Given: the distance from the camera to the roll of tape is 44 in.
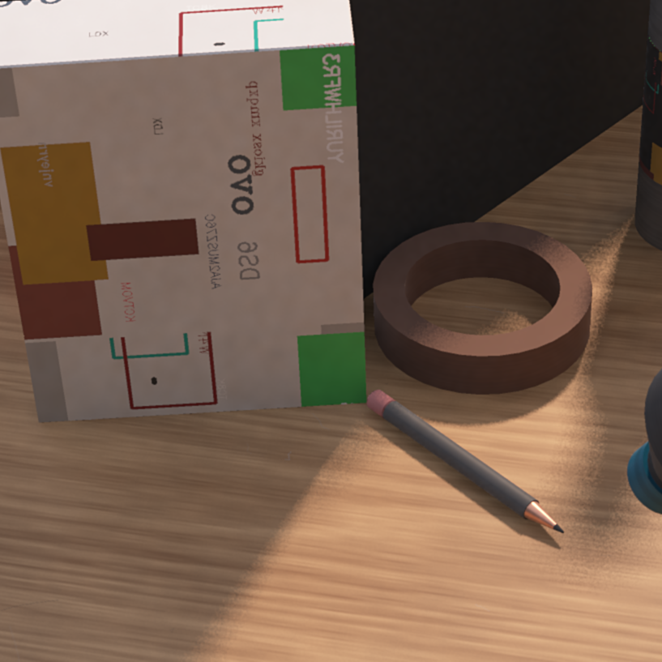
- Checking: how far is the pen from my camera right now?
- roughly 42.4 in
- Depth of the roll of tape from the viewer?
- 44 in
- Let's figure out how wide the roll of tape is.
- roughly 5 in
